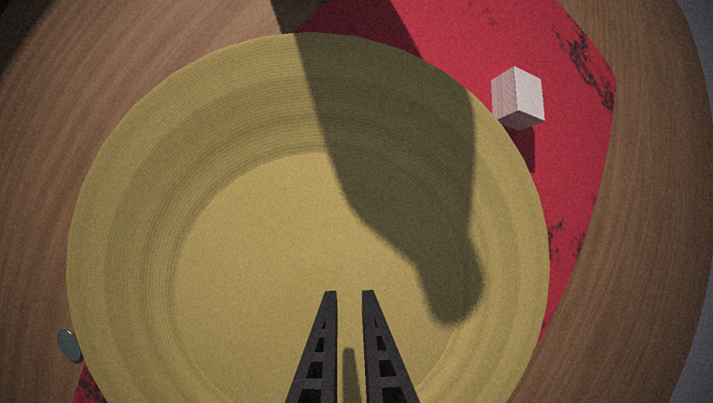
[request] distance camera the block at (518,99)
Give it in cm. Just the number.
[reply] 13.8
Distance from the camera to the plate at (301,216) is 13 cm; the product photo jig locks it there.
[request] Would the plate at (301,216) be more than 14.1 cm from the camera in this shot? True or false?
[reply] False.
